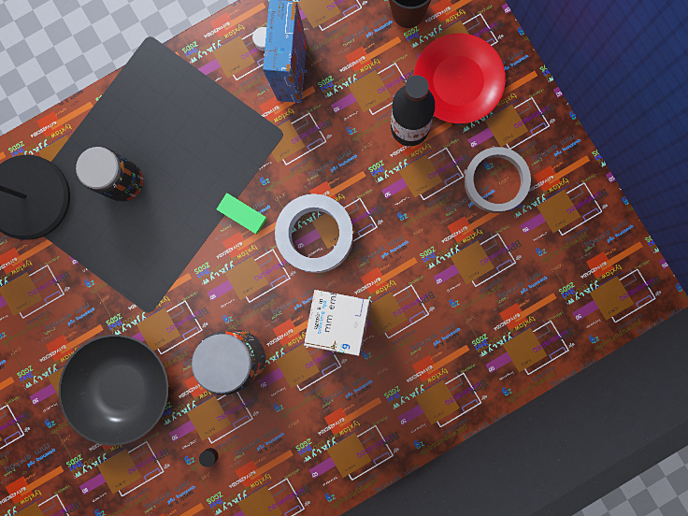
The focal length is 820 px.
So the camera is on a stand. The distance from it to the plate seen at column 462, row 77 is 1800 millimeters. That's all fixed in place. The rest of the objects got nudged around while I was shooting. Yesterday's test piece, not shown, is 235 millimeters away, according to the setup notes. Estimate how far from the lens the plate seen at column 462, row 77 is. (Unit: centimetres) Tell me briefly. The depth is 180 centimeters.
